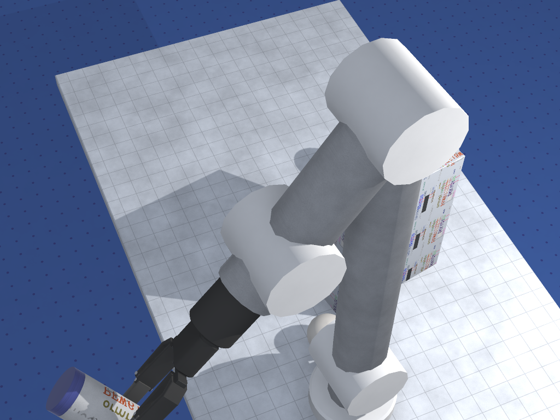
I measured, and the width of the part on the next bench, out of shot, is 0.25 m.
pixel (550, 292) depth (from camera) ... 2.55 m
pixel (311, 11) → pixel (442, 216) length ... 0.73 m
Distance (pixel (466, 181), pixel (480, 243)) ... 0.15 m
